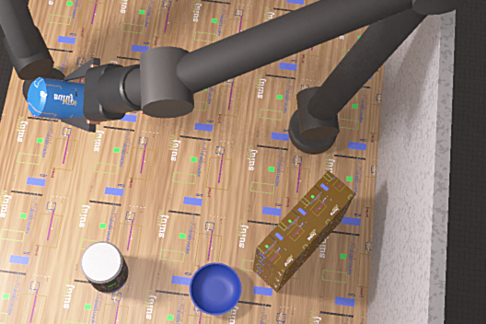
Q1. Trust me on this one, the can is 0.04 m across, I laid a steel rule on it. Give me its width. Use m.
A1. 0.04 m

